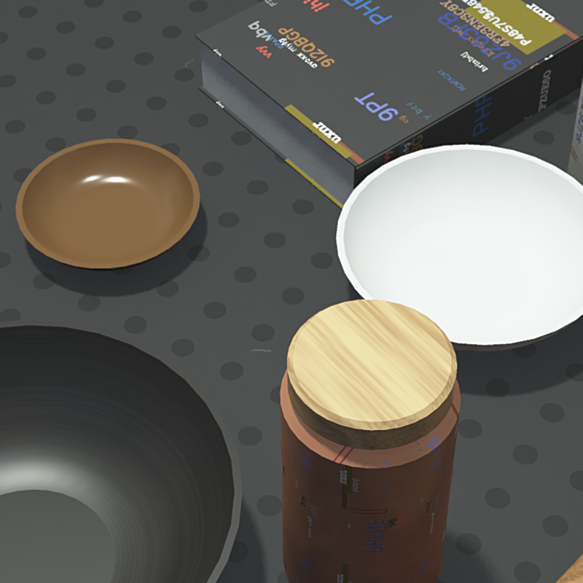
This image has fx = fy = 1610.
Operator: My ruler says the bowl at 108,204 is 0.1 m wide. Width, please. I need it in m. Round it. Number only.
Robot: 0.1
